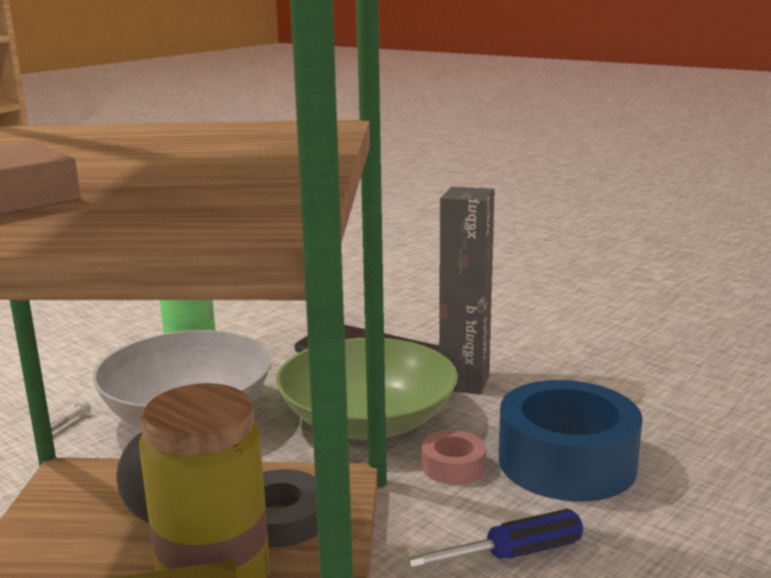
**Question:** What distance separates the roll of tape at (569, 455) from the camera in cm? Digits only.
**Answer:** 65.6

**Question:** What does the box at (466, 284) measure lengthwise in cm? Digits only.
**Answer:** 19.5

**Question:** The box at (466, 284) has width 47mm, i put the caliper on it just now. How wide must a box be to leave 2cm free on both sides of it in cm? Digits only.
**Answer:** 8.7

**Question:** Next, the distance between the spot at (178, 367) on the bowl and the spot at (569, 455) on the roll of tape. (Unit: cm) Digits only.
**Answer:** 39

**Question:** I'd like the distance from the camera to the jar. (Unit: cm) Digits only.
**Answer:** 50.3

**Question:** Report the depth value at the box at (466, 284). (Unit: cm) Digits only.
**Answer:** 80

